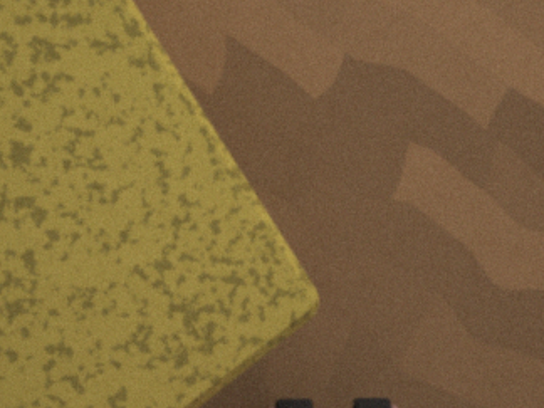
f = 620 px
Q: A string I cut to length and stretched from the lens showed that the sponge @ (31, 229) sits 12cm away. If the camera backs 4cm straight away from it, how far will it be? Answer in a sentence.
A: It works out to 16cm.
